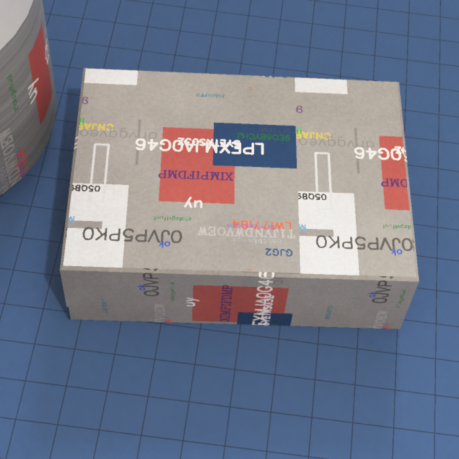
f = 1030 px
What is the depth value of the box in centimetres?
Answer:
26.2 cm.
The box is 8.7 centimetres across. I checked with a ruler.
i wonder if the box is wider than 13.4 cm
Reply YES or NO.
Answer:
NO.
